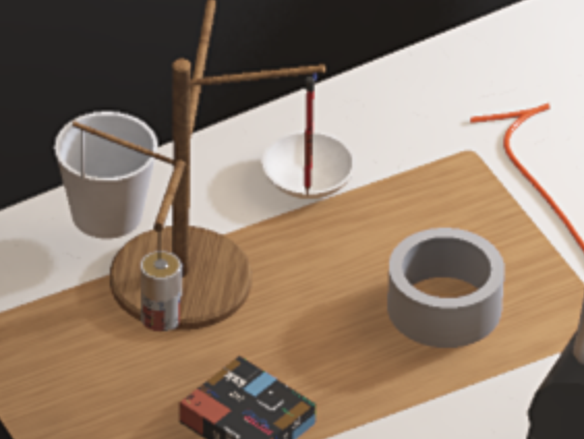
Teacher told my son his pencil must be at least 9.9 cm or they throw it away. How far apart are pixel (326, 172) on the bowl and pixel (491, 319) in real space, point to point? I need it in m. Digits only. 0.24
